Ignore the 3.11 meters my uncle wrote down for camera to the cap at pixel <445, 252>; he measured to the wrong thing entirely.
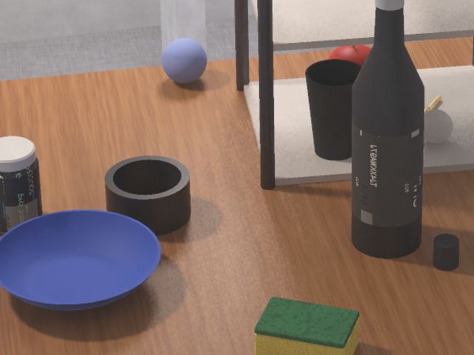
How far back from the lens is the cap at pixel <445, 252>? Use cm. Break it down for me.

Physical size ≈ 2.6 cm
Opposite edges: (434, 252), (458, 253)
Apparent size = √((458 - 434)² + (253 - 252)²) = 24 px
Focal length ≈ 1930 px
Depth = focal length × physical size / apparent size = 1930 × 2.6 / 24 = 209.1 cm
